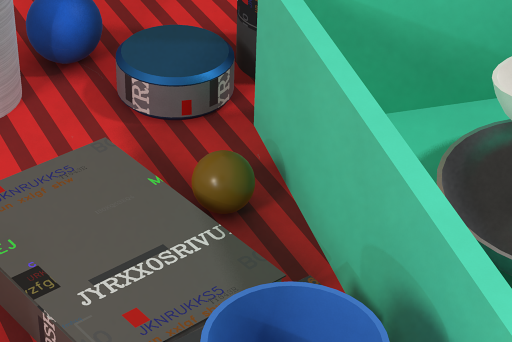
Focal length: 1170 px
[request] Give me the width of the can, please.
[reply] about 8.3 cm
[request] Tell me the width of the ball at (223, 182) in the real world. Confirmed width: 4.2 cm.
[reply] 4.2 cm
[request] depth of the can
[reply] about 87.6 cm
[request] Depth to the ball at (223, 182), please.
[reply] about 76.9 cm
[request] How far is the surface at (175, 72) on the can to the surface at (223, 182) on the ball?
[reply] about 14 cm
